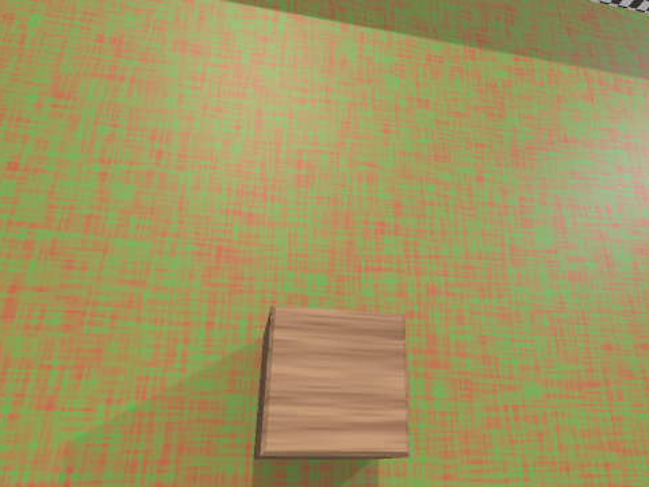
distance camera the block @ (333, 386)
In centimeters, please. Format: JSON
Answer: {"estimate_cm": 14.4}
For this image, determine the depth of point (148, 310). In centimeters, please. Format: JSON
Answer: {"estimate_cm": 18.4}
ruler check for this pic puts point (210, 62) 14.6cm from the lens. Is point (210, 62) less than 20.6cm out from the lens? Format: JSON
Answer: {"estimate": true}
